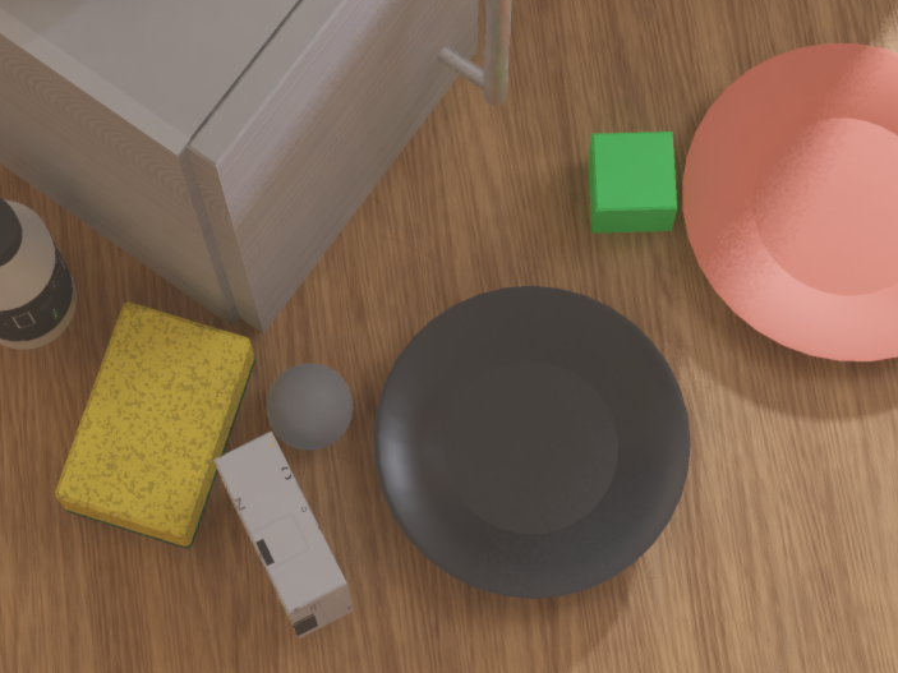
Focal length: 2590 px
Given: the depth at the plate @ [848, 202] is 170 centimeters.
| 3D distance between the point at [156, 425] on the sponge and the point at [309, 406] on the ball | 9.6 centimeters |
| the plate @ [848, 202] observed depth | 170 centimeters |
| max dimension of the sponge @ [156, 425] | 13.5 centimeters |
